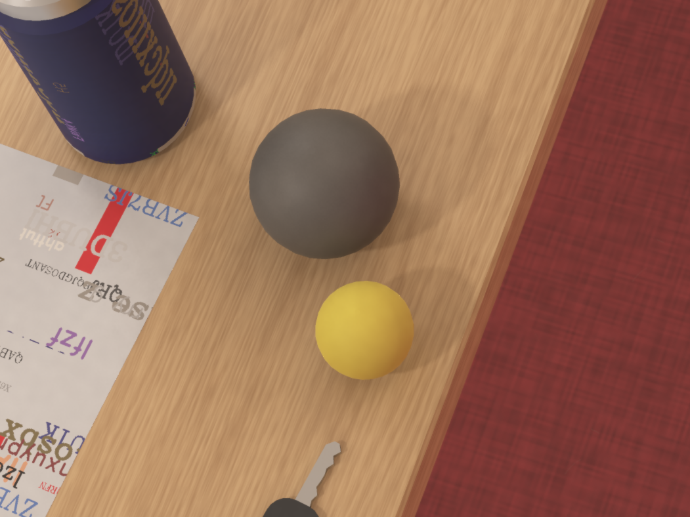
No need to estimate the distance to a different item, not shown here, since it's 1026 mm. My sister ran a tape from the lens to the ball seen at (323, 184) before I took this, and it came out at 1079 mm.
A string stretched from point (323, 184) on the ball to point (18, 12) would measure 187 mm.
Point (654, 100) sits 2468 mm from the camera.
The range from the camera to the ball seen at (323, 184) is 1079 mm.
